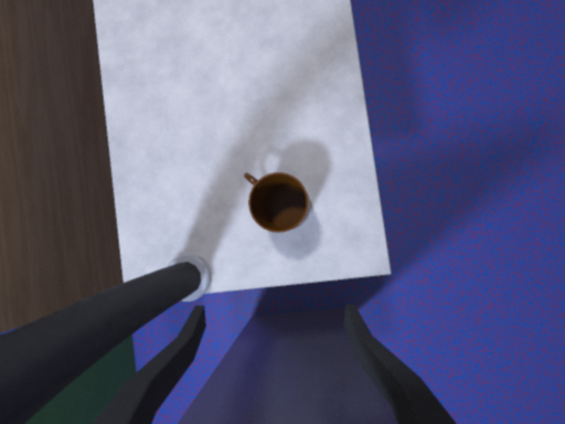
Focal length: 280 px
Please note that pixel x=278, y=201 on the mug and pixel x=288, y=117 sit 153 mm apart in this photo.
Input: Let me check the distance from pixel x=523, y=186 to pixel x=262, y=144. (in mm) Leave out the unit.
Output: 1338
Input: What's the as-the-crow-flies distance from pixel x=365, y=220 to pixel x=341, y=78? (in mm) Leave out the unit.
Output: 253
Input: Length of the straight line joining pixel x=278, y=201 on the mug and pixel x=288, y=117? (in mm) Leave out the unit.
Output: 153
